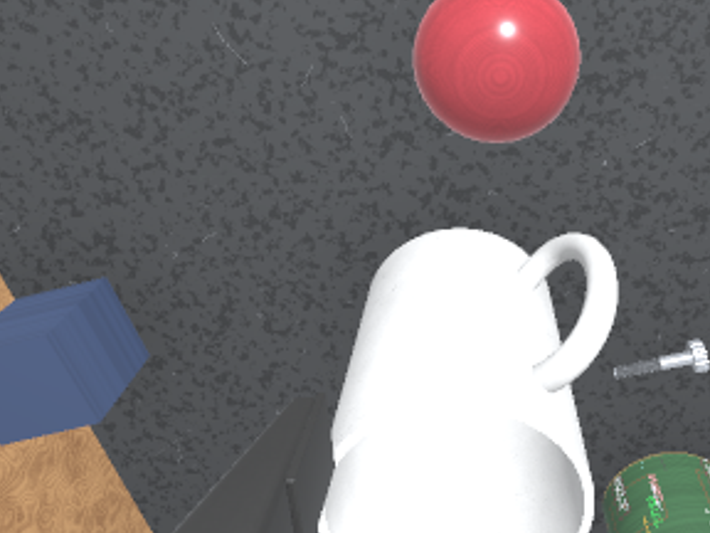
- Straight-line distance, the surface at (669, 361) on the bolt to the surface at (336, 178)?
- 0.17 m
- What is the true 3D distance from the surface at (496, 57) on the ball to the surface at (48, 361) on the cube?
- 0.205 m
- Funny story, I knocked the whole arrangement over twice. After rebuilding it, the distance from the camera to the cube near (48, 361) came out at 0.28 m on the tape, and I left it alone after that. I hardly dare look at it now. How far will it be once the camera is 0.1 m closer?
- 0.18 m
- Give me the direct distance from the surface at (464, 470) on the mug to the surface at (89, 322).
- 0.167 m
